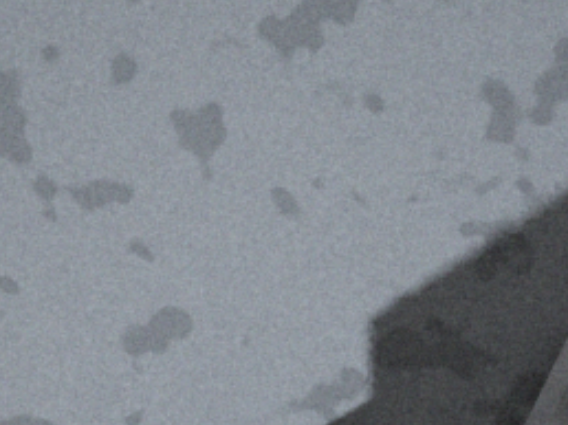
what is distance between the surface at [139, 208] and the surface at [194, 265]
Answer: 1 cm
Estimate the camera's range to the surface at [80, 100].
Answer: 11 cm
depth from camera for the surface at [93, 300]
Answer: 12 cm
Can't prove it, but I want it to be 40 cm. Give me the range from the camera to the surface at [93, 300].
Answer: 12 cm
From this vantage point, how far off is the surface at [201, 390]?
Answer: 12 cm
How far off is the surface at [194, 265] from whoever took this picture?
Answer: 11 cm
